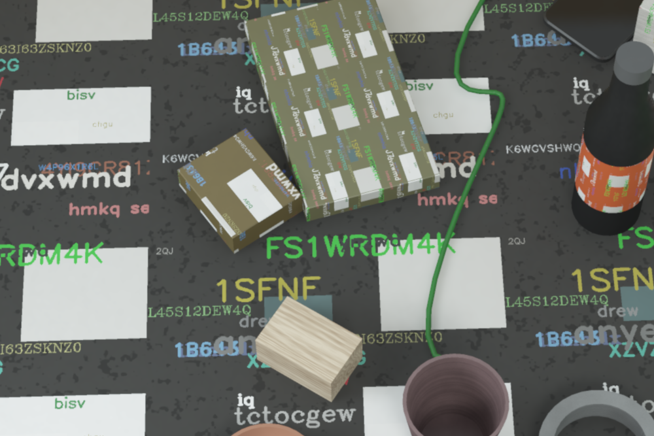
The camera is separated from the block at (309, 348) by 1.78 m.
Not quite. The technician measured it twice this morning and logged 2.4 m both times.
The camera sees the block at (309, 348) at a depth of 2.4 m.
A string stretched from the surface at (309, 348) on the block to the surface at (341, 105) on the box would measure 0.33 m.
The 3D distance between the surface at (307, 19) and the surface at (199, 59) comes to 0.14 m.
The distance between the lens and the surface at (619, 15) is 2.66 m.
